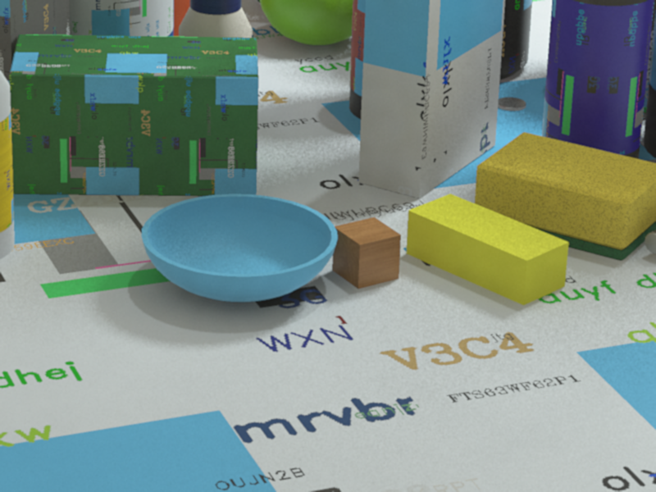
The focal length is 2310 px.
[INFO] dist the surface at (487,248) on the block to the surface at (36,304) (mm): 230
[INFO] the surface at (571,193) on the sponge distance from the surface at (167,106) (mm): 225
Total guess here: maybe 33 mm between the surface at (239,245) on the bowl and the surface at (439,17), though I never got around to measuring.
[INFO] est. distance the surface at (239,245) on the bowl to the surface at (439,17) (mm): 169
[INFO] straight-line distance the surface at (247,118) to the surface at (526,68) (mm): 280
